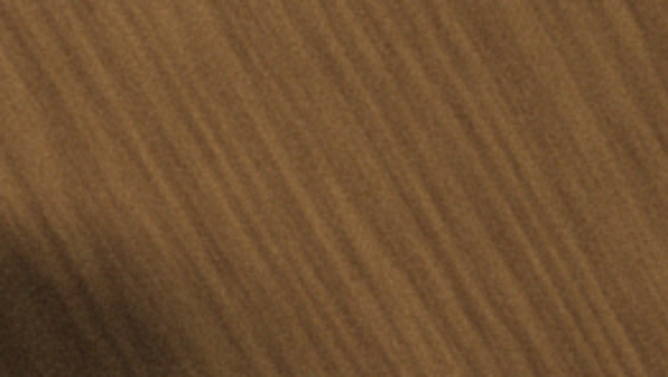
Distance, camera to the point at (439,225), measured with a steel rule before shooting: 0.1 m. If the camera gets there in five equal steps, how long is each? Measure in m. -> 0.02
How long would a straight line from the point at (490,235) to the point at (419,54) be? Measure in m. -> 0.02
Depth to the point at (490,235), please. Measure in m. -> 0.101
